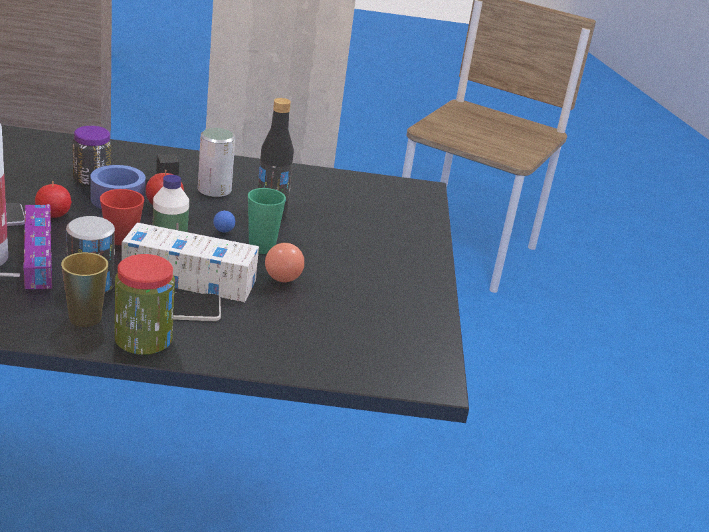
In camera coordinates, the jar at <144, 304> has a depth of 1.4 m.
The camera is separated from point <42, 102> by 3.8 m.
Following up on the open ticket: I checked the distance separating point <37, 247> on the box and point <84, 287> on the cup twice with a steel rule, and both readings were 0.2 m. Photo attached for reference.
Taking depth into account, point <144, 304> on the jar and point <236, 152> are 2.4 m apart.
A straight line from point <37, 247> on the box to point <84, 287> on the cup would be 0.2 m long.
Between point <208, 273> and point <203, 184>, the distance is 0.4 m.
